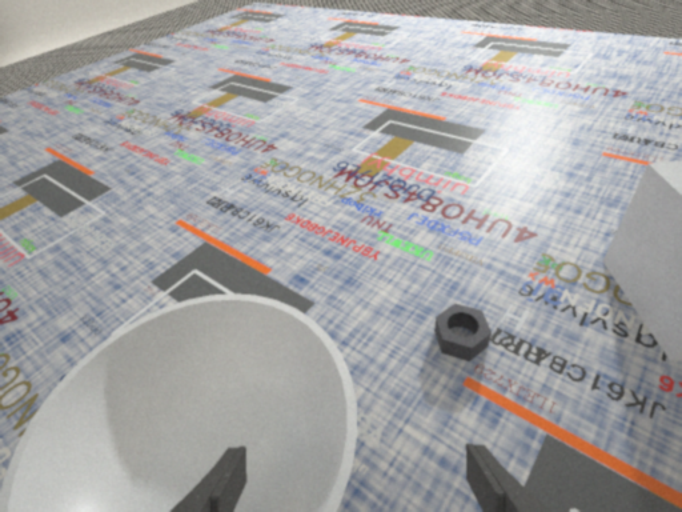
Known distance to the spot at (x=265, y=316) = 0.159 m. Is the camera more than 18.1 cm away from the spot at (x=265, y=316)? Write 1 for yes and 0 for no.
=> 0
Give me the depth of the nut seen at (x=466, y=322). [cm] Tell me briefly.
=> 17.2 cm.
